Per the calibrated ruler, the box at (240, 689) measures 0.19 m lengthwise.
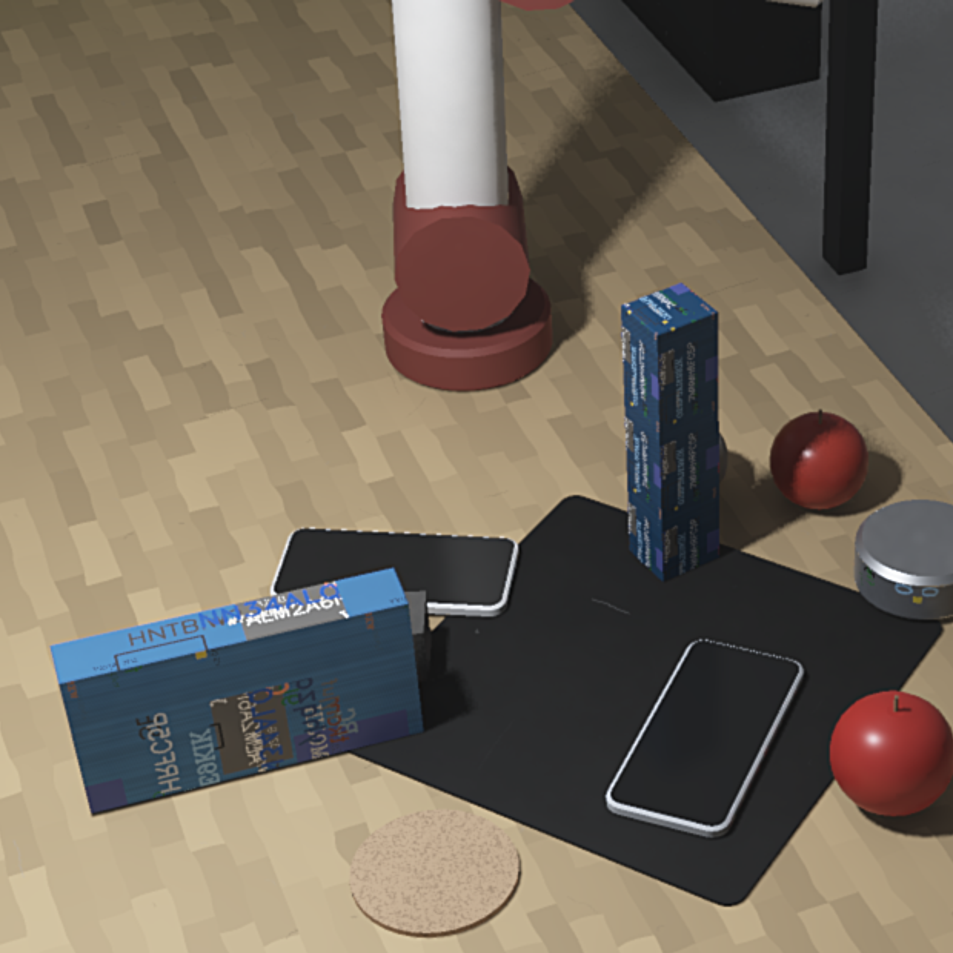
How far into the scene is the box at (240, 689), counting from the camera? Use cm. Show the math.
Real span: about 19.0 cm (from the question)
Edge pixels: (69, 729), (412, 649)
Apparent span = sqrt((412 - 69)^2 + (729 - 649)^2) = 352 px
Focal length: about 2370 px
Distance = focal length * real span / apparent span = 2370 * 19.0 / 352 = 127.9 cm
